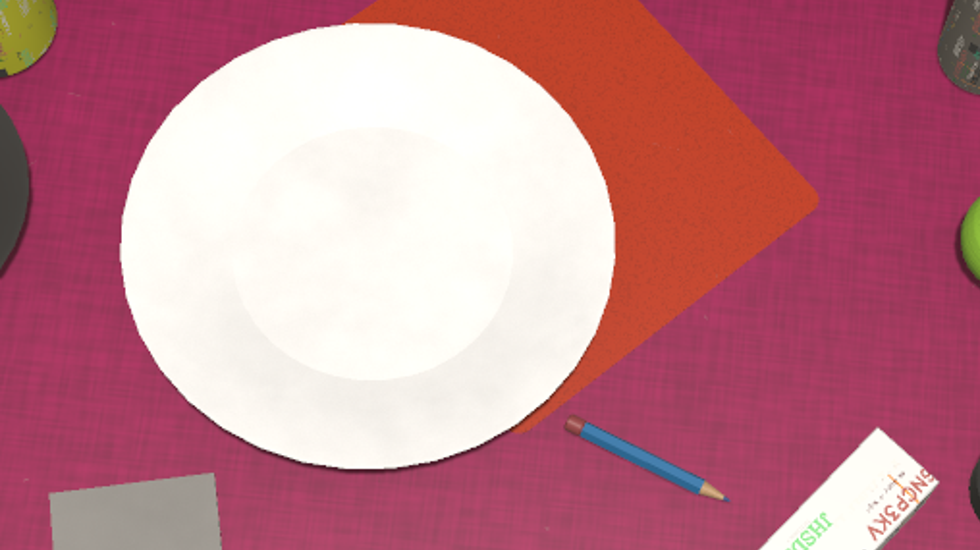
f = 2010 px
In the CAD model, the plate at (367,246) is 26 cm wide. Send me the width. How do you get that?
Physical size = 26.0 cm (your figure)
There's nothing to calculate: the width is 26.0 cm.
